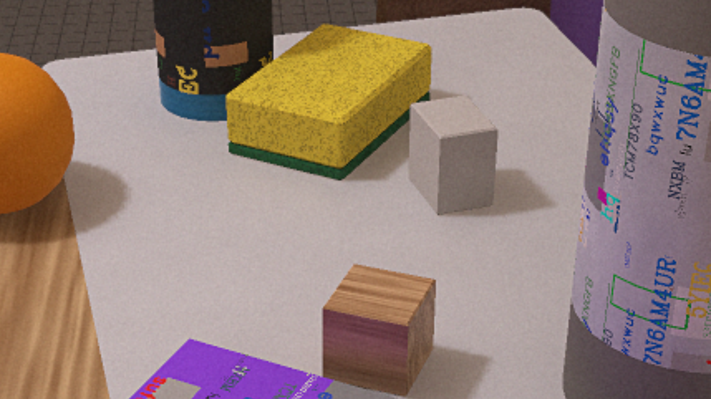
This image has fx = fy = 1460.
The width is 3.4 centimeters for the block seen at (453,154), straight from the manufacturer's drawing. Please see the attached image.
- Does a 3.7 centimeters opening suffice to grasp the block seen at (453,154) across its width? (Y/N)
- Y
